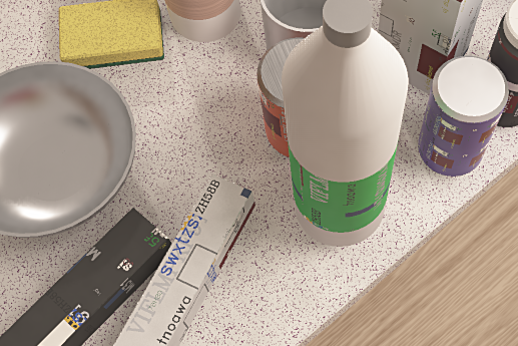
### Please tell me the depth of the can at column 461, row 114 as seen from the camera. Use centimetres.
65.4

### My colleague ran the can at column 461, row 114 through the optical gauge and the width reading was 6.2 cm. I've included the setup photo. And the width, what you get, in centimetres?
6.2

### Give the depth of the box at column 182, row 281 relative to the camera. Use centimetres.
67.8

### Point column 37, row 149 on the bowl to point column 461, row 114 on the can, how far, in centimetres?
41.4

